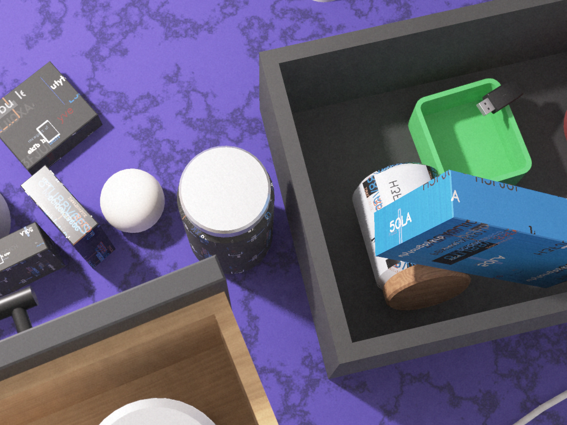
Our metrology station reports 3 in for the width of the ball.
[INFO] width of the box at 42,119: 4 in
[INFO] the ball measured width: 3 in
